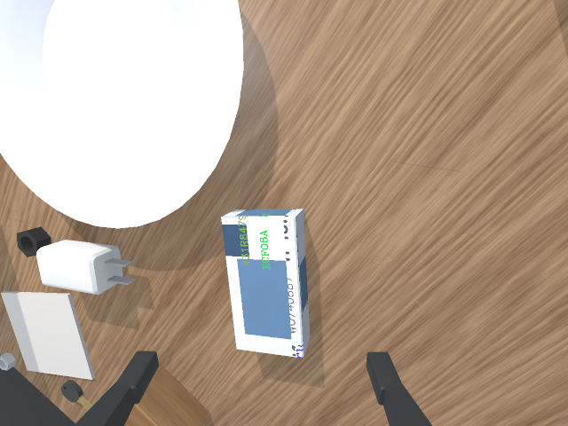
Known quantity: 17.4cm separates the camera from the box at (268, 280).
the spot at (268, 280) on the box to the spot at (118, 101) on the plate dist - 15.7cm
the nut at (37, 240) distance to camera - 23.9cm
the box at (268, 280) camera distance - 17.4cm
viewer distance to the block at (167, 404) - 22.8cm
